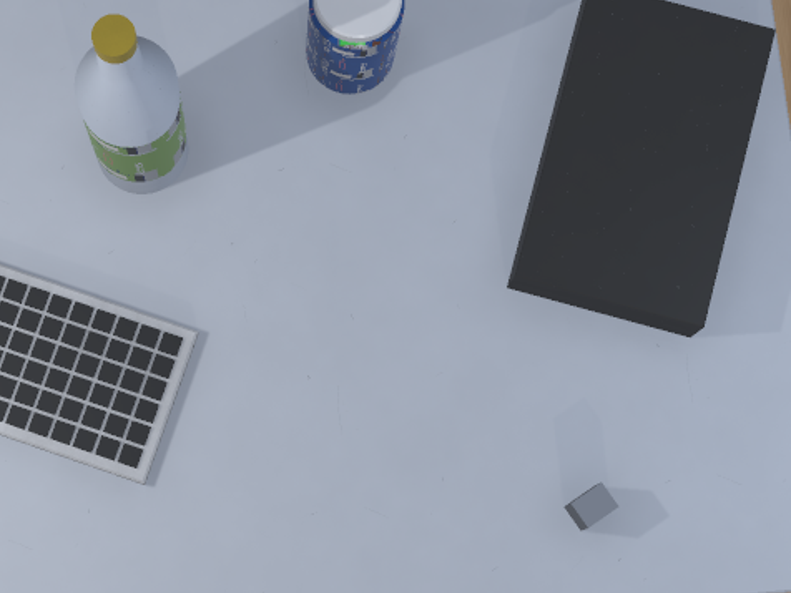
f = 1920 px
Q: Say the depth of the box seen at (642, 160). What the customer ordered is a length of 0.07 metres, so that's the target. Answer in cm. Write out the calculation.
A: Actual span ~ 25.8 cm
Opposite edges: (603, 313), (683, 6)
Span in the image = sqrt((683 - 603)**2 + (313 - 6)**2) = 317 px
Depth = focal length * actual span / span in the image = 1920 * 25.8 / 317 = 156.3 cm
